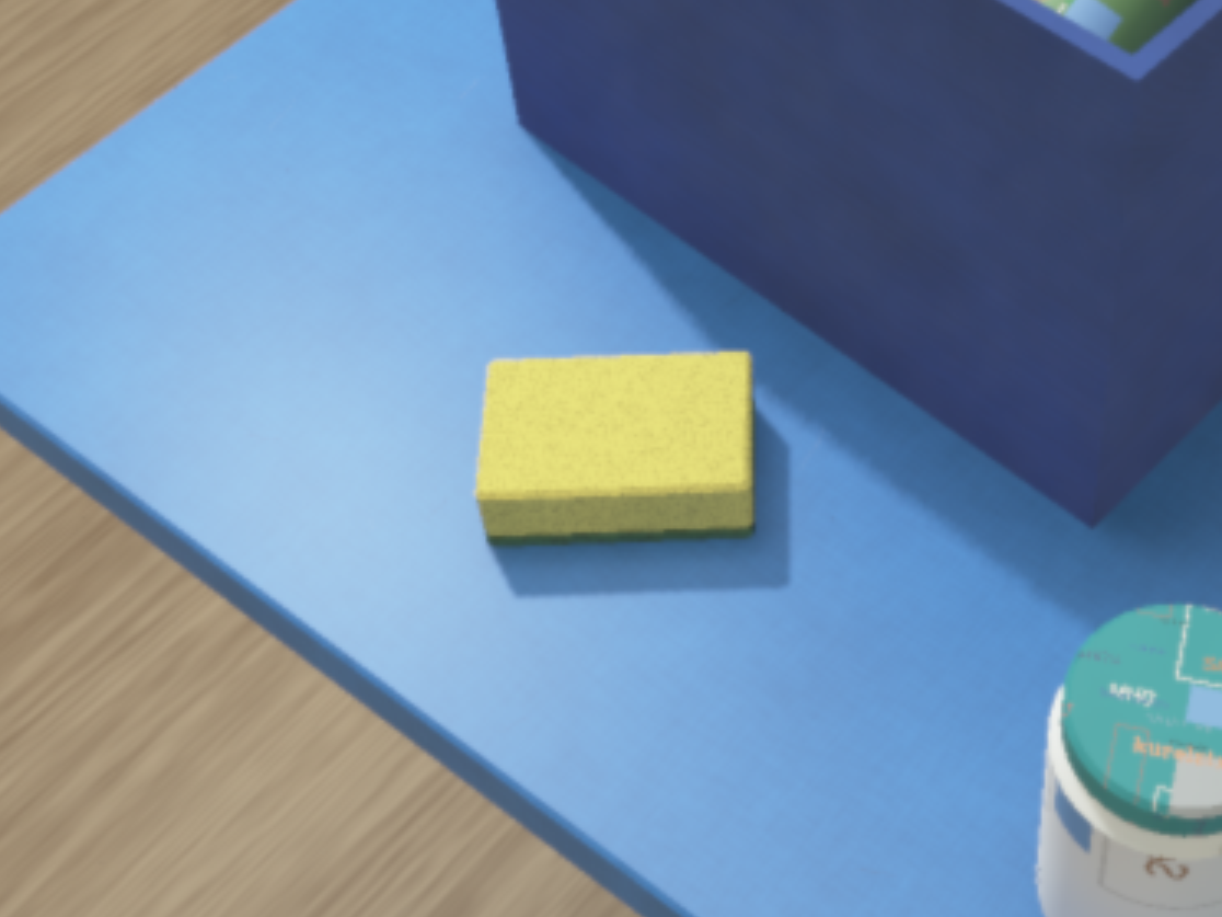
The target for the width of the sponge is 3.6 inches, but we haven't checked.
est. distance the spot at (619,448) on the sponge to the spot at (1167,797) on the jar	10.1 inches
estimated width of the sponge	2.6 inches
